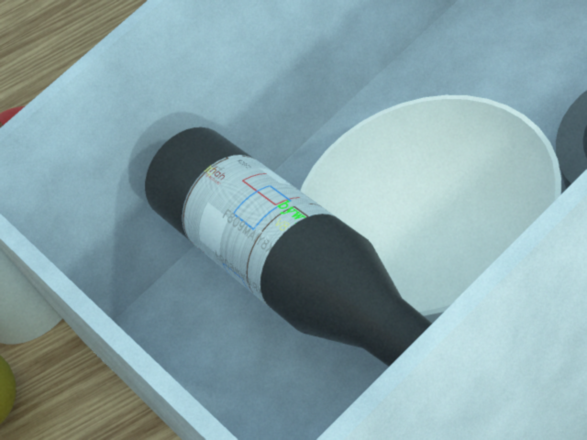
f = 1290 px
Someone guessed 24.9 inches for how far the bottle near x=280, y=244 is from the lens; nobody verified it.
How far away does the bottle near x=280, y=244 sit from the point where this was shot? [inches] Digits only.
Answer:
26.1
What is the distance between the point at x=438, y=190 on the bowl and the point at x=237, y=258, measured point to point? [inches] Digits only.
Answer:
6.5
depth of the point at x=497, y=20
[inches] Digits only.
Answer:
34.3
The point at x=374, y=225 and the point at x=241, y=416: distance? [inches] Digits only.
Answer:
5.6
